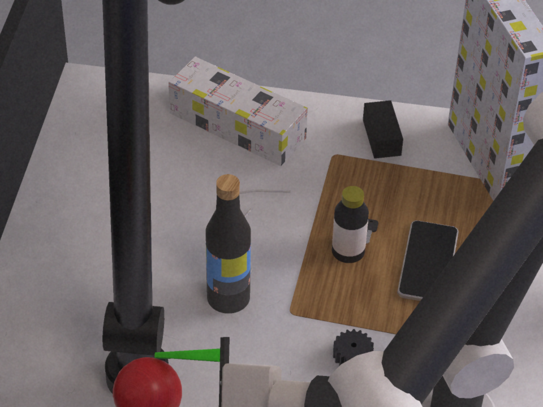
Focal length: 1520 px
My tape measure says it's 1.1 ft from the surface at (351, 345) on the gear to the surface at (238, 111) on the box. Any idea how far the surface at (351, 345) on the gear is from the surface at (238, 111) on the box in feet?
1.1
